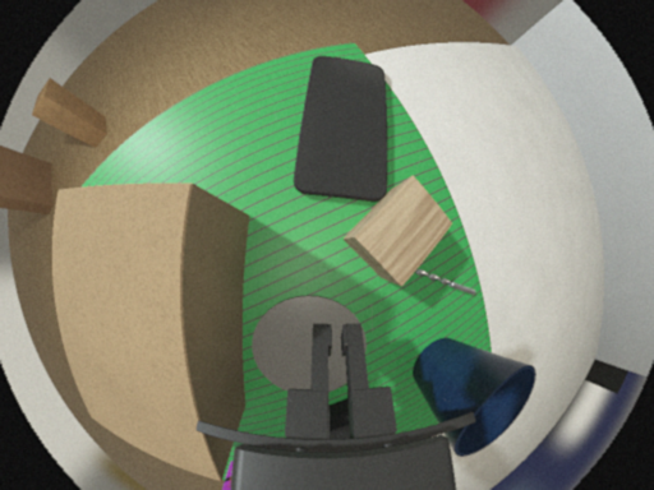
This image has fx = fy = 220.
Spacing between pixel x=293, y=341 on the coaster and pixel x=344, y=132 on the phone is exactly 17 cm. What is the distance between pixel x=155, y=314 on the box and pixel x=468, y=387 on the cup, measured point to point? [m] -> 0.174 metres.
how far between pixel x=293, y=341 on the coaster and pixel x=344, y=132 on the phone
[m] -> 0.17 metres.
